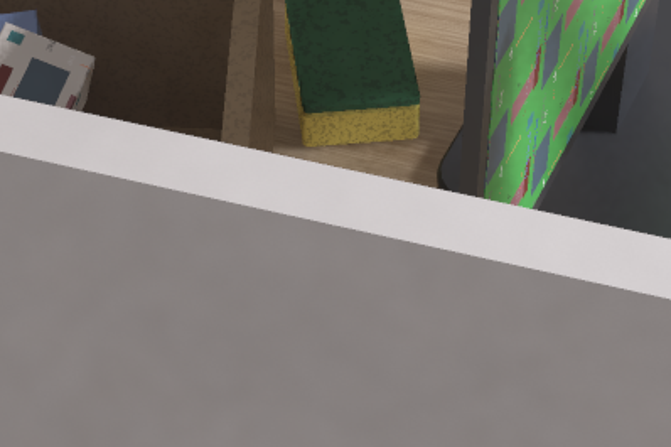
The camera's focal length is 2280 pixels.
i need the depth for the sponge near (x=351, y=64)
124.5 centimeters
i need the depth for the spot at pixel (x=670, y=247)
56.5 centimeters
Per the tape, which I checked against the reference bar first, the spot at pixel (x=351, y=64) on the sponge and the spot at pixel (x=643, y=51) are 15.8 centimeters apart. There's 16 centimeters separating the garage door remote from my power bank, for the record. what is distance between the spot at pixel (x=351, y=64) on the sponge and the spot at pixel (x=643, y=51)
15.8 centimeters
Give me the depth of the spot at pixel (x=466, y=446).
61.3 centimeters
